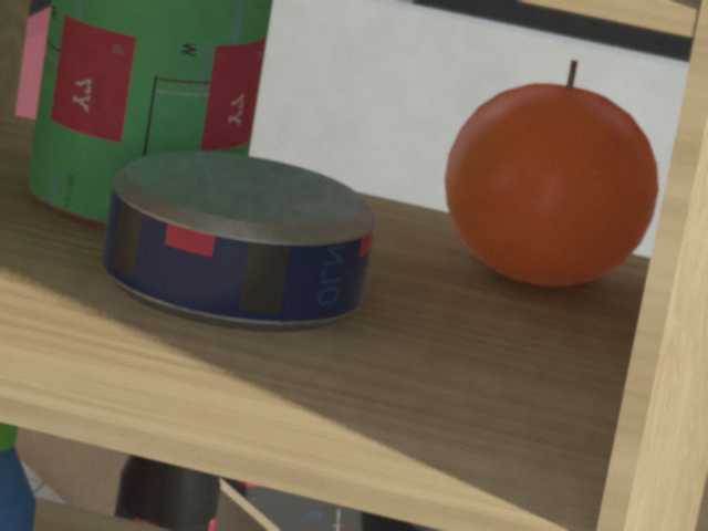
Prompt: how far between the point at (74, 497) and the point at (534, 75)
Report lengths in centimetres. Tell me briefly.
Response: Just about 60 centimetres.

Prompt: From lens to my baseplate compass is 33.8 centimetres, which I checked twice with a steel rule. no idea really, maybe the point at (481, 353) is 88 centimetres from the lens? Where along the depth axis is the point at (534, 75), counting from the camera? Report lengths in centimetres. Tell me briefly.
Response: The depth is 205.8 centimetres.

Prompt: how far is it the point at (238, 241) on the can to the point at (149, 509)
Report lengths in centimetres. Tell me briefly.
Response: Roughly 45.2 centimetres in a straight line.

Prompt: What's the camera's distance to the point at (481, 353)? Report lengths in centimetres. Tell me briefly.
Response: 96.3 centimetres, roughly.

